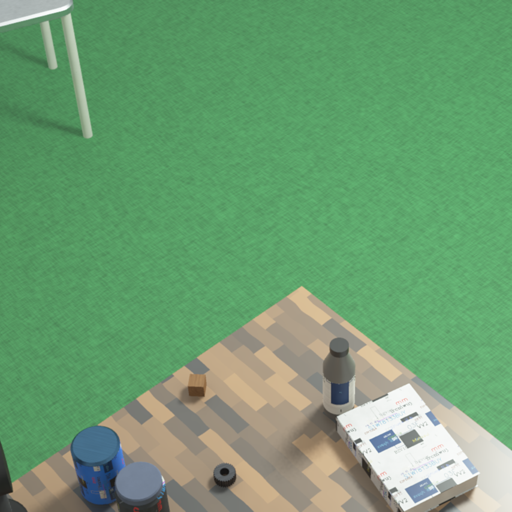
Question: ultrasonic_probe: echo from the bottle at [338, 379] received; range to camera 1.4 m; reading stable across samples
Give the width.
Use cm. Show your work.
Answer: Depth = 140.0 cm (given)
Opposite edges: (322, 378), (354, 378)
Size in the image = 354 - 322 = 32 px
Focal length ~ 1190 px
Actual size = depth * size in the image / focal length = 140.0 * 32 / 1190 = 3.8 cm
